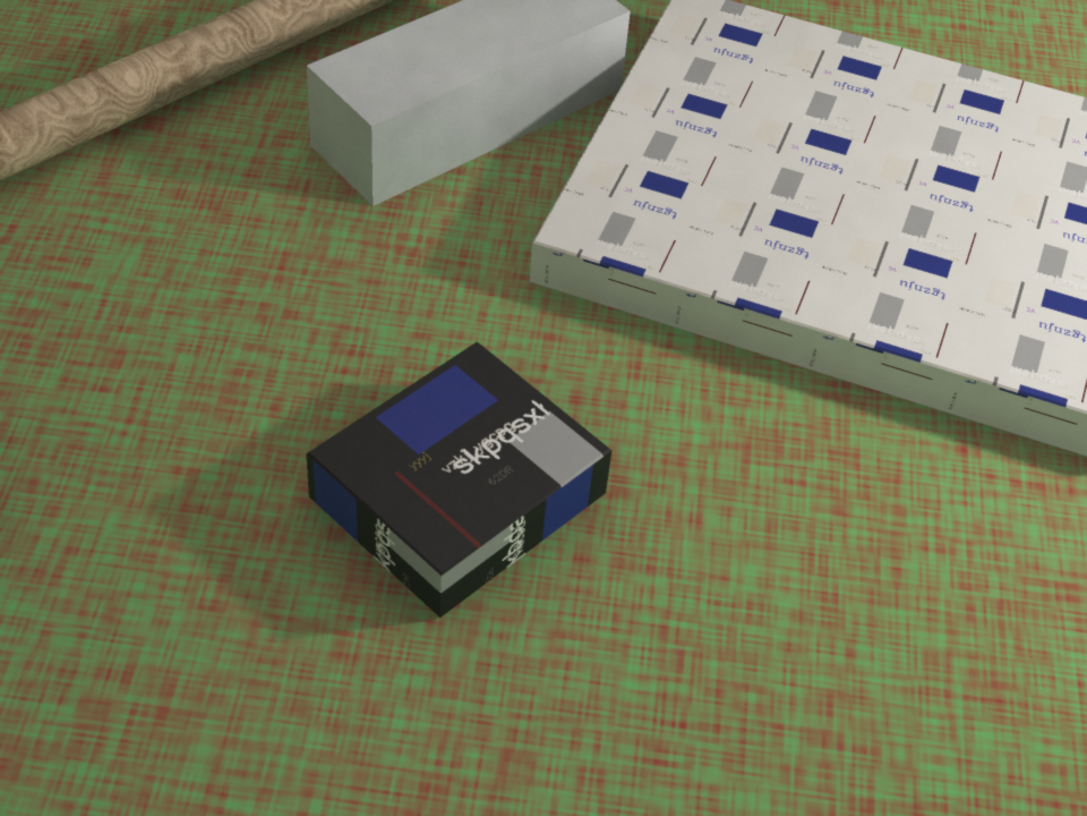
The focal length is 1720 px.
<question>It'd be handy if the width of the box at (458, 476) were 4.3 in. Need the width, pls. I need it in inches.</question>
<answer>3.3 in</answer>
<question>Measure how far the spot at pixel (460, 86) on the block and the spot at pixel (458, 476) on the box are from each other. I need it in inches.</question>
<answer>7.5 in</answer>
